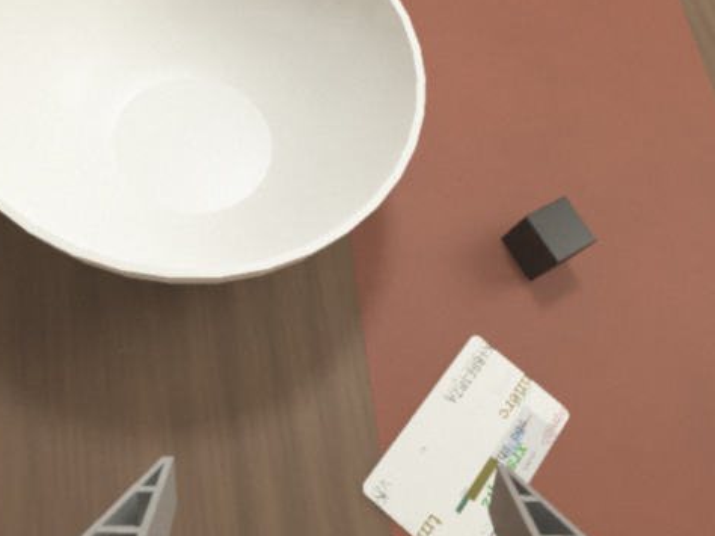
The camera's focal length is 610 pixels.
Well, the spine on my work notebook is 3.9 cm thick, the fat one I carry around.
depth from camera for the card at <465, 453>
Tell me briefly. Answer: 25.6 cm, roughly.
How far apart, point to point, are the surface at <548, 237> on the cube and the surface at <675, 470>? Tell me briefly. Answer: About 11.7 cm.
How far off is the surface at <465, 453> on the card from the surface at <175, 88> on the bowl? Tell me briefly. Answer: Approximately 20.8 cm.
